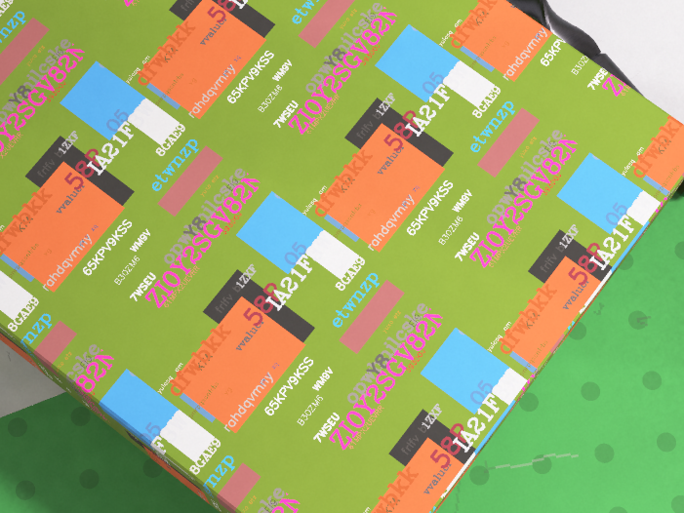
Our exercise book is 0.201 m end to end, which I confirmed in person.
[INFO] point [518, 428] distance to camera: 0.517 m
